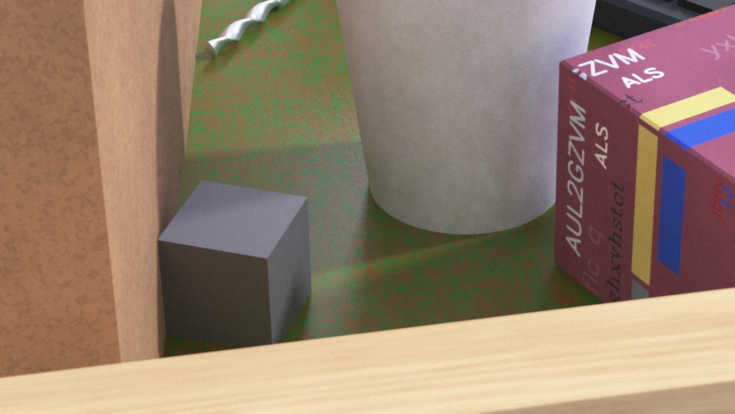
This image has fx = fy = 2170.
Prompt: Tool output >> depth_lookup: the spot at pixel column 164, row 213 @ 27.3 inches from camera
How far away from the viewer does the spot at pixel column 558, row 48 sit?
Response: around 27.3 inches

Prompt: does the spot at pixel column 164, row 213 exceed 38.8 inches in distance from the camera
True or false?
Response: false

